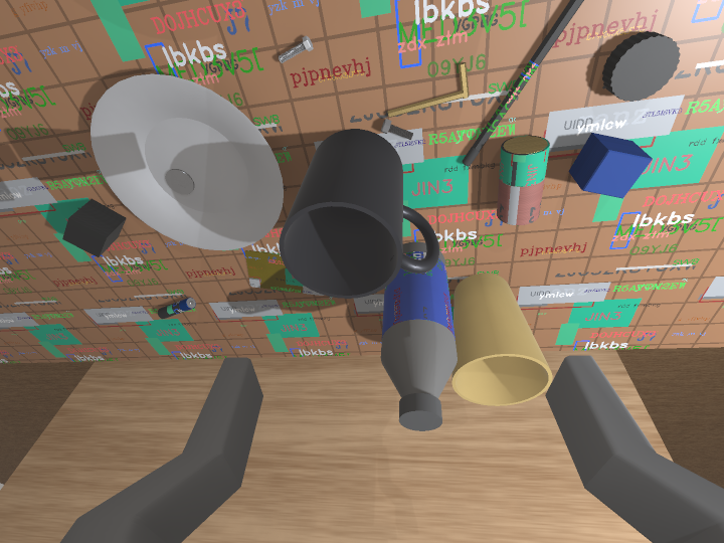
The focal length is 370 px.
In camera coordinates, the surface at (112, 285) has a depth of 439 millimeters.
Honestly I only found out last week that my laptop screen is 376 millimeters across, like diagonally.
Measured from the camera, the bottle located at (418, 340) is 271 millimeters away.
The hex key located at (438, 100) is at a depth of 264 millimeters.
